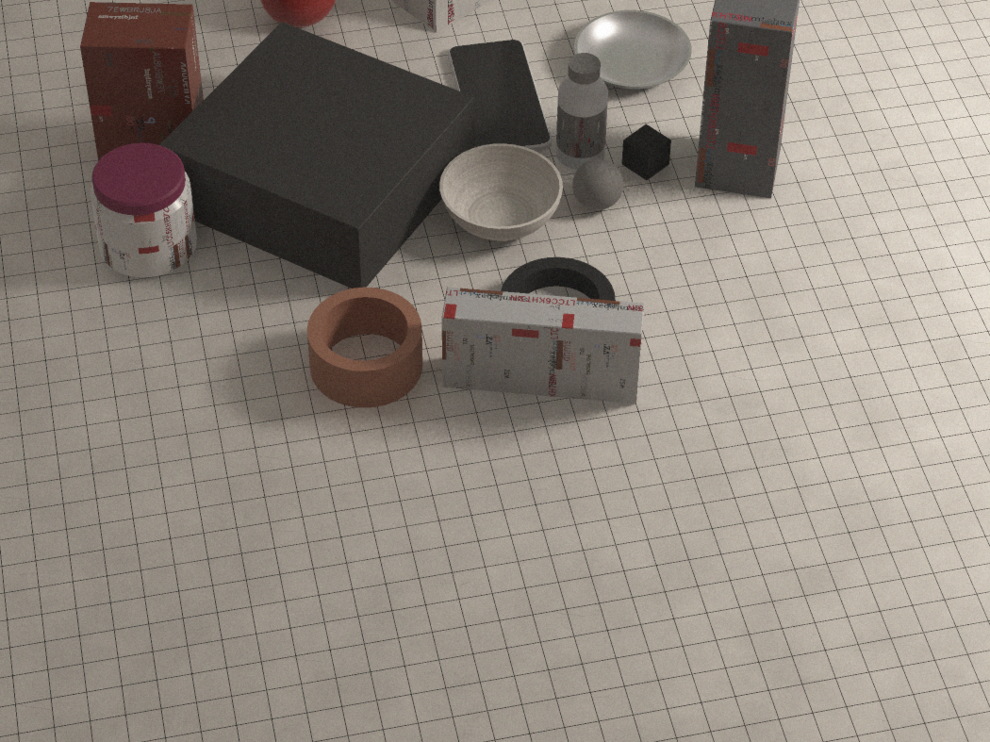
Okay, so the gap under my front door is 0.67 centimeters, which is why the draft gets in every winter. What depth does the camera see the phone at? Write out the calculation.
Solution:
Actual size ≈ 6.3 cm
Edges: (476, 105), (535, 87)
Apparent size = √((535 - 476)² + (105 - 87)²) = 62 px
Focal length ≈ 2400 px
Depth = focal length × actual size / apparent size = 2400 × 6.3 / 62 = 243.9 cm
